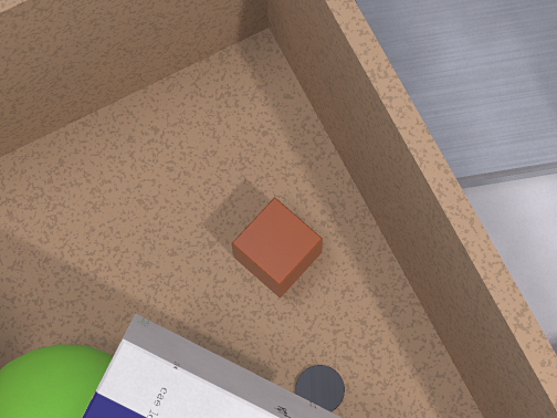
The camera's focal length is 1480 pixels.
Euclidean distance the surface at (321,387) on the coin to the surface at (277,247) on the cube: 5.5cm
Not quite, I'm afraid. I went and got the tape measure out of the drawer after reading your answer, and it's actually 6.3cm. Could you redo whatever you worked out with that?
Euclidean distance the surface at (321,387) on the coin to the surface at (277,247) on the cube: 6.3cm
